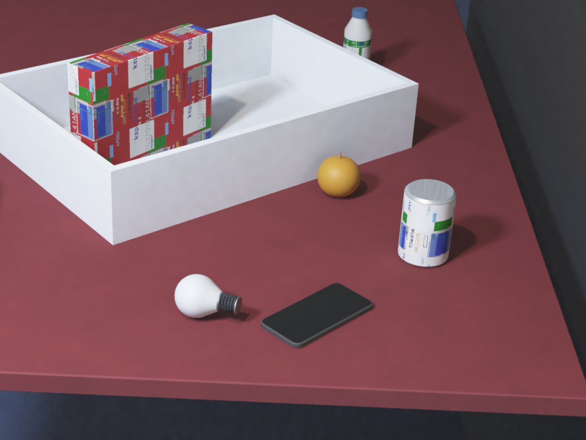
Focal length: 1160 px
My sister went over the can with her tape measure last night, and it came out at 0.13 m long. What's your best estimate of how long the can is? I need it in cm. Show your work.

True span ≈ 13.0 cm (from the question)
There's nothing to calculate: the length is 13.0 cm.
